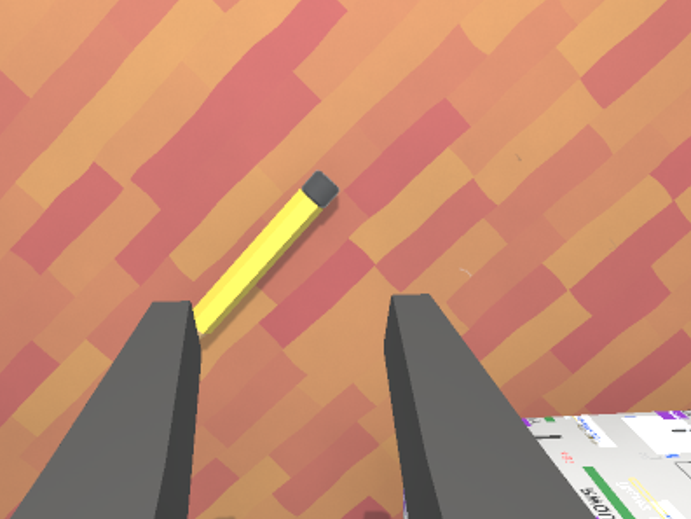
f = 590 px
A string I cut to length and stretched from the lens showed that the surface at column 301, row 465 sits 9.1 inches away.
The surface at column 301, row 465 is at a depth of 9.1 inches.
